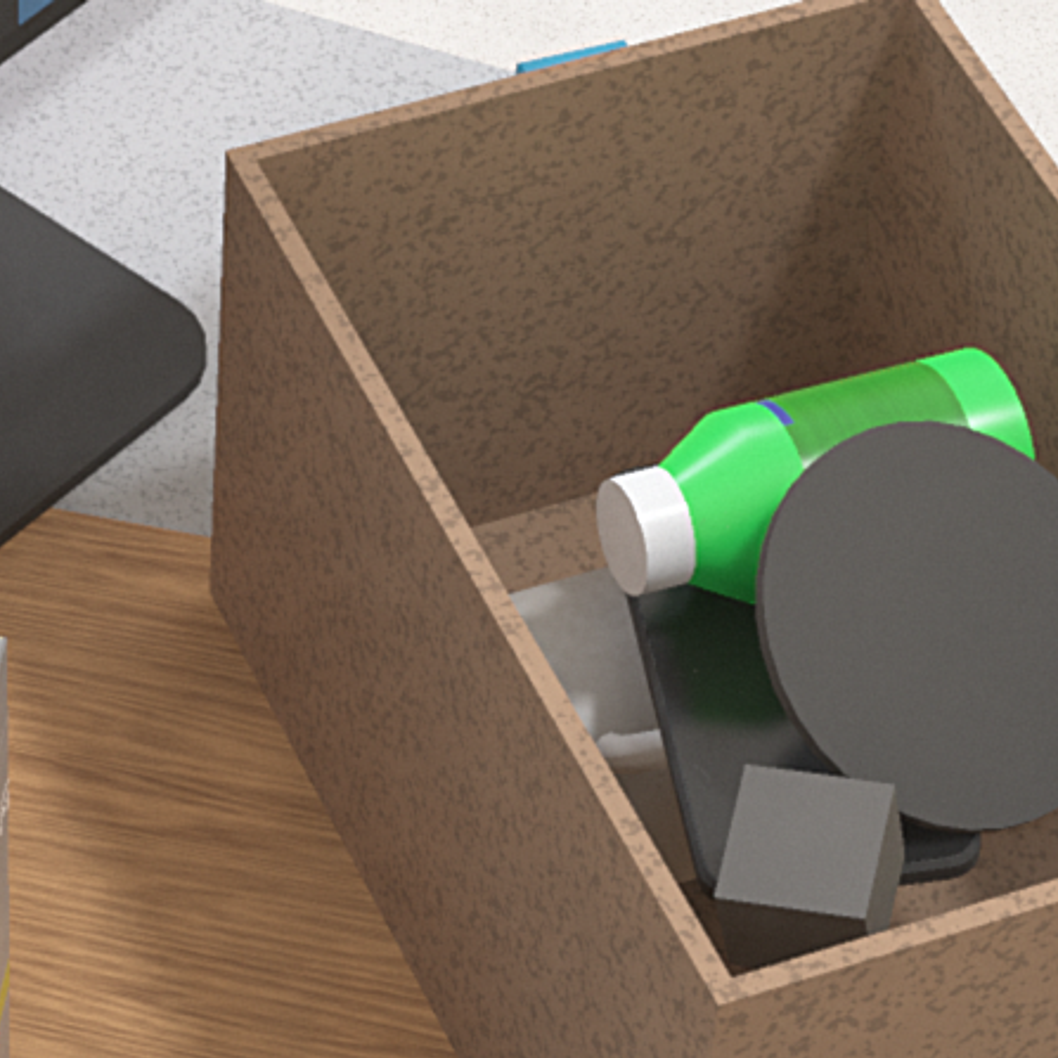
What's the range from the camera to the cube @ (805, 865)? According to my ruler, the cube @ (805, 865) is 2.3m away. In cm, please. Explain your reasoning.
Depth ≈ 230.0 cm (your figure)
No estimate is needed, so the answer is 230.0 cm.
